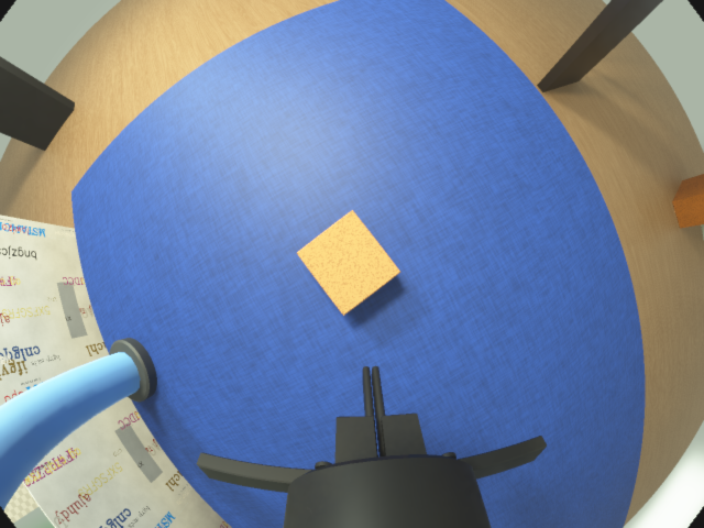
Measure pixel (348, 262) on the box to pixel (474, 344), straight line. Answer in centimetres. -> approx. 16.2 cm
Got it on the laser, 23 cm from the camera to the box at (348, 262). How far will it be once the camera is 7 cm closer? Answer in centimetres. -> 16 cm
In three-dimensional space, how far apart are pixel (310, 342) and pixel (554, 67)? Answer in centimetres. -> approx. 154.5 cm
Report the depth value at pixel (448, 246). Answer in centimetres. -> approx. 25.9 cm
